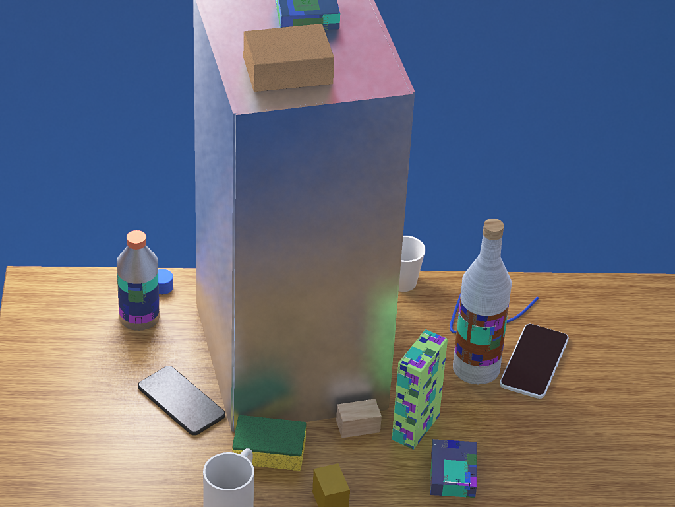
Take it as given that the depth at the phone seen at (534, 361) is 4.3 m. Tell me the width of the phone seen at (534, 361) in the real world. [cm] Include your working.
Depth: about 430.0 cm (your figure)
Edge pixels: (513, 352), (555, 370)
Size in the image = sqrt((555 - 513)^2 + (370 - 352)^2) = 46 px
Focal length: about 1970 px
Physical size = depth * size in the image / focal length = 430.0 * 46 / 1970 = 10.0 cm
